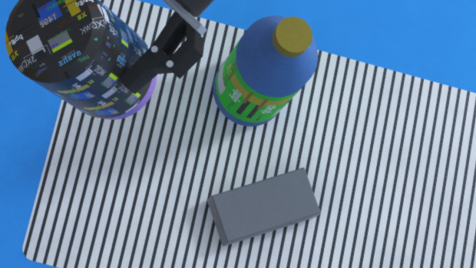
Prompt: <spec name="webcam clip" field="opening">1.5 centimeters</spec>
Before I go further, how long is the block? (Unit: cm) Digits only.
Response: 9

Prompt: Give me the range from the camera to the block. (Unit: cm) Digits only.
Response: 124

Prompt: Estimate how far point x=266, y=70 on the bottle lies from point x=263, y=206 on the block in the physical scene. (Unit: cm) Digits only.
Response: 14

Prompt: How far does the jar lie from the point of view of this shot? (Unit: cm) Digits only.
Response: 91

